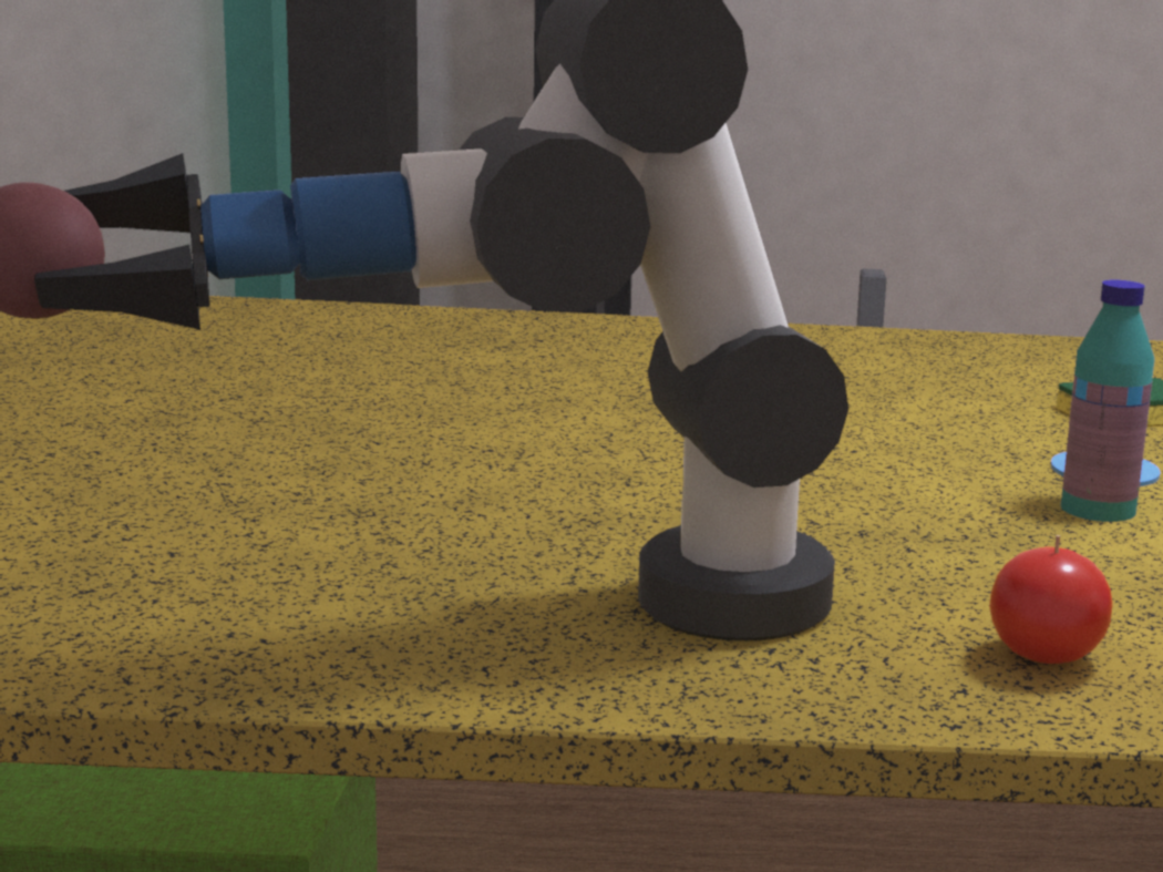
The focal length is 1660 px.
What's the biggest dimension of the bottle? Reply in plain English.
Maybe 17.3 centimeters.
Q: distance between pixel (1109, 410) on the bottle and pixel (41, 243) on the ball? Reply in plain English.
The distance is about 70.8 centimeters.
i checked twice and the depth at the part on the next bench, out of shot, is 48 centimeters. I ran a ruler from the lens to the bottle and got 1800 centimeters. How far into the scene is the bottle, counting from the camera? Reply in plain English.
That 1800 centimeters doesn't fit this picture. I'd estimate 117.9 centimeters.
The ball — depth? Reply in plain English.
About 78.8 centimeters.
